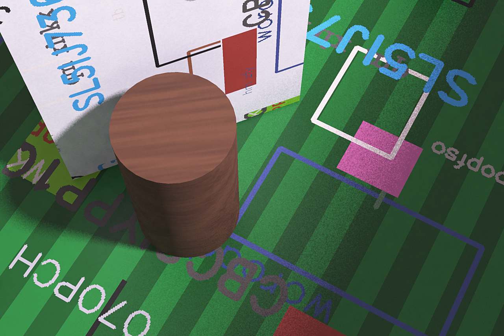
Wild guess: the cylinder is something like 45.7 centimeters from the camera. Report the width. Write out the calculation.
Distance ~ 24.5 cm
Edges: (125, 183), (236, 144)
Span in the image = sqrt((236 - 125)**2 + (183 - 144)**2) = 118 px
Focal length ~ 780 px
Real span = distance * span in the image / focal length = 24.5 * 118 / 780 = 3.7 cm
